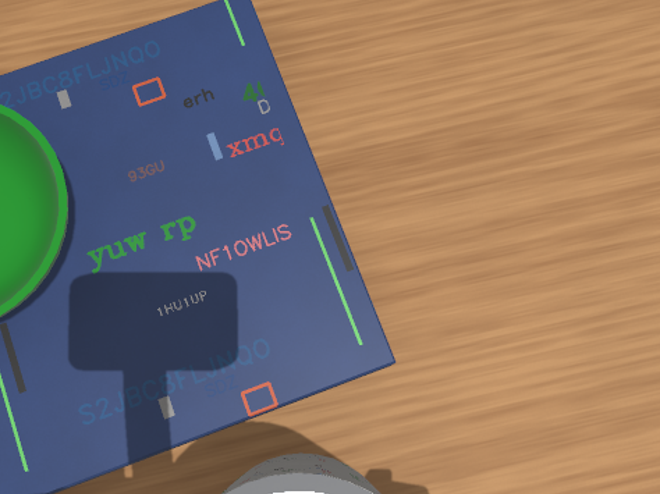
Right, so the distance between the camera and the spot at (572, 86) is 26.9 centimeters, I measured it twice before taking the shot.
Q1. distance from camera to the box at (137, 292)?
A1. 22.8 centimeters

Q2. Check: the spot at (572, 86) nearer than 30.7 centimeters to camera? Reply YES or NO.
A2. YES

